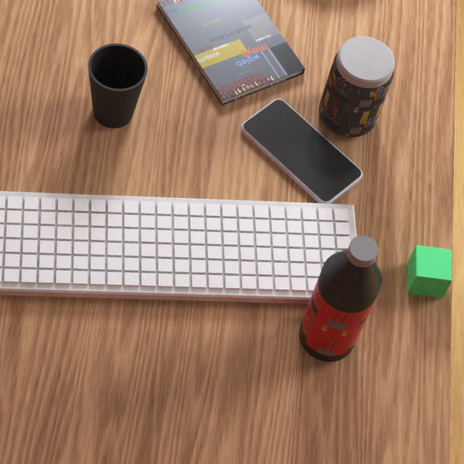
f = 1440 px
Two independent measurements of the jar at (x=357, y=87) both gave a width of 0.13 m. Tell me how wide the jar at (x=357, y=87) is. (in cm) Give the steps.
Physical span ≈ 13.0 cm (from the question)
No estimate is needed, so the answer is 13.0 cm.
